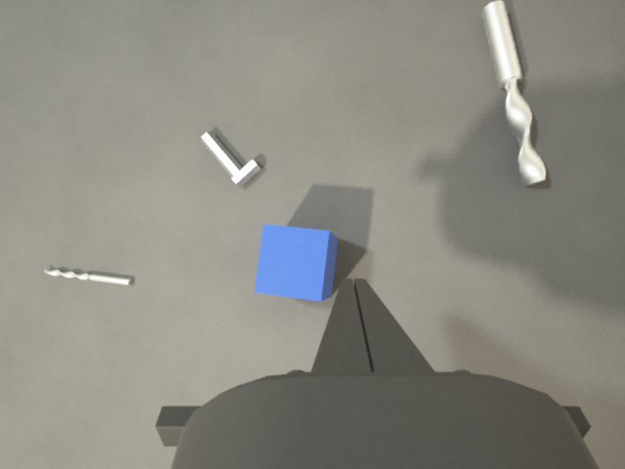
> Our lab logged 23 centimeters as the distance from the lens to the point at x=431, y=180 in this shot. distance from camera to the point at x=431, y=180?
23 centimeters.
